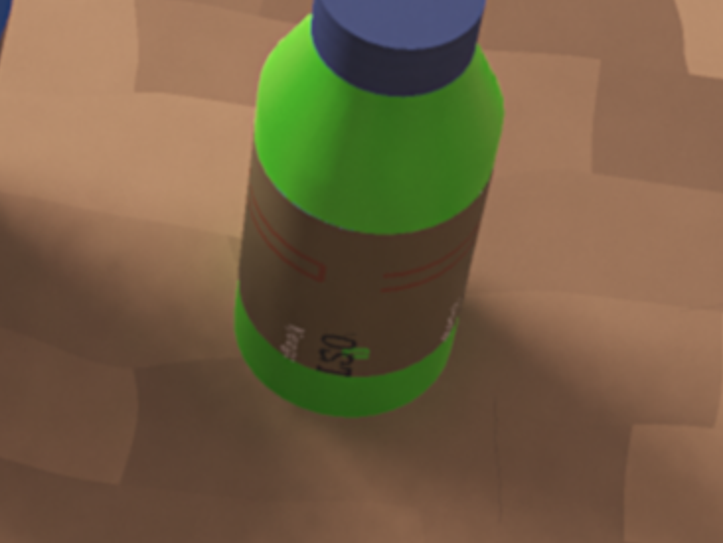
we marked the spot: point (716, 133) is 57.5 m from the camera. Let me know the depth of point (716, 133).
It looks closer to 57.5 centimetres, so I'd double-check that 57.5 m.
